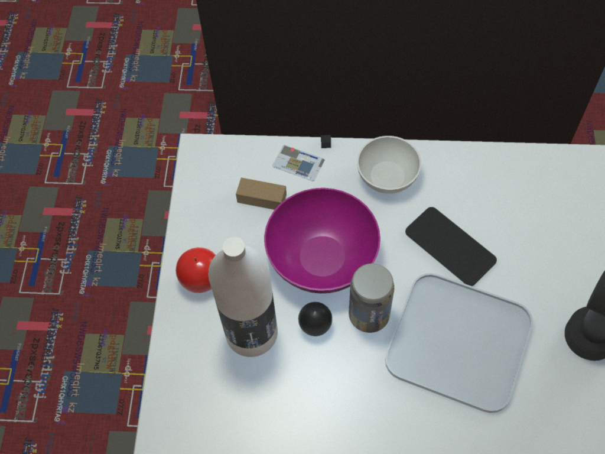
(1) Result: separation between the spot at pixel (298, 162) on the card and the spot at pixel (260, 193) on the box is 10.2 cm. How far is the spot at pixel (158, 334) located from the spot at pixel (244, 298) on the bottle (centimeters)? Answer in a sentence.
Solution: I get 26.4 cm.
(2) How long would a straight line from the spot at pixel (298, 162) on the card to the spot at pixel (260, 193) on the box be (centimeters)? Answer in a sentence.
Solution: I get 10.2 cm.
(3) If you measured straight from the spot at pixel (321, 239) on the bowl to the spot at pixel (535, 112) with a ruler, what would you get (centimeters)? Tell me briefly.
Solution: 77.3 cm
